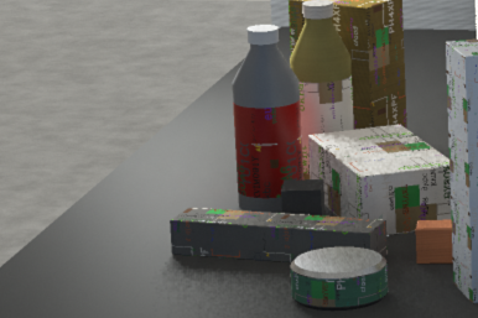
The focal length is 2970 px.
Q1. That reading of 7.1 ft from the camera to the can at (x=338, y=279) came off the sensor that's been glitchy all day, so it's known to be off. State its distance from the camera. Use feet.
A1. 8.5 ft

